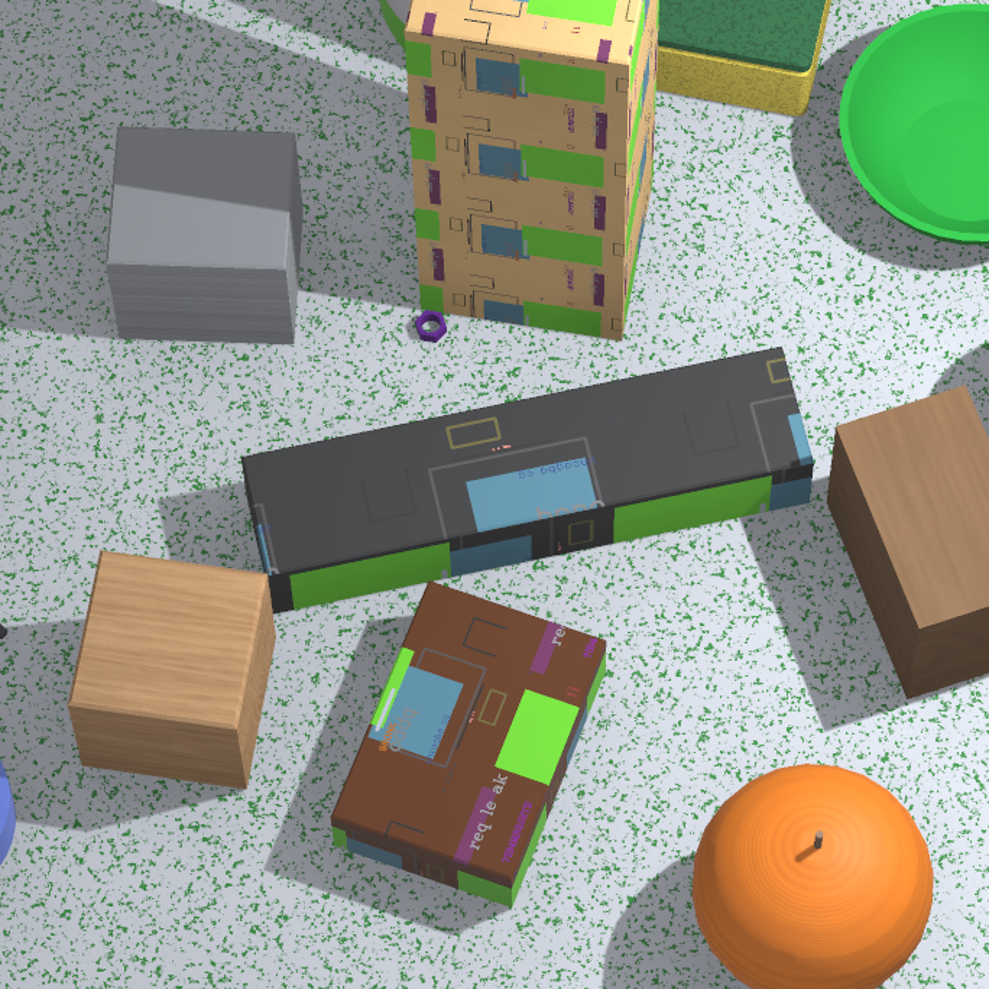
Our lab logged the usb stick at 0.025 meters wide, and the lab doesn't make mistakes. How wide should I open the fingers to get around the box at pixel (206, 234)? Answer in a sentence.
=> Edge to edge, the box at pixel (206, 234) spans 0.07 meters.
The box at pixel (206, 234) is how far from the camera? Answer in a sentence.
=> Seen from the camera, the box at pixel (206, 234) lies at a depth of 1.64 meters.
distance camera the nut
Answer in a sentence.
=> The camera sees the nut at a depth of 1.69 meters.
